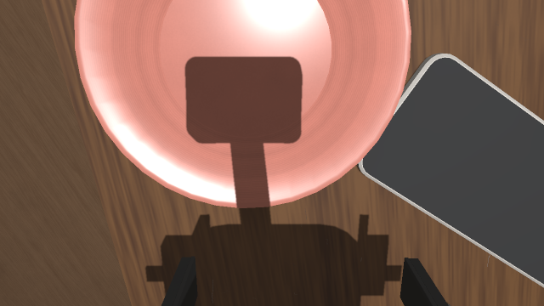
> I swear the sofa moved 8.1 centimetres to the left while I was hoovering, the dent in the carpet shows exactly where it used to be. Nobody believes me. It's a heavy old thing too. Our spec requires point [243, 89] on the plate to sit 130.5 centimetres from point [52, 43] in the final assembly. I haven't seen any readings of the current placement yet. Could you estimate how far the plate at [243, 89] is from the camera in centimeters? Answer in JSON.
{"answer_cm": 20.4}
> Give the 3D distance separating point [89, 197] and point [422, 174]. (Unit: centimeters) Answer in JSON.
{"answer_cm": 114.8}
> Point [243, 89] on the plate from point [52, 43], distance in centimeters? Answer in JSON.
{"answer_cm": 104.2}
